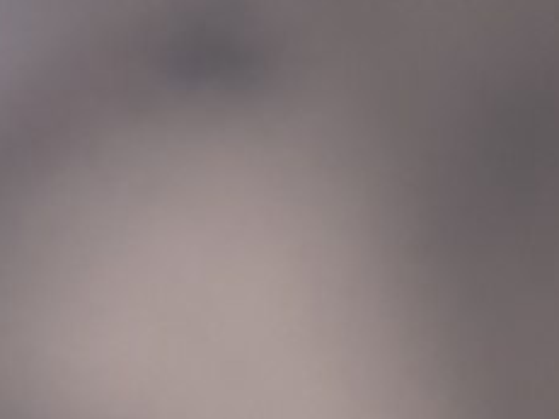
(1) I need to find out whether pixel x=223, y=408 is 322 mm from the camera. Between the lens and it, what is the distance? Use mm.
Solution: 347 mm
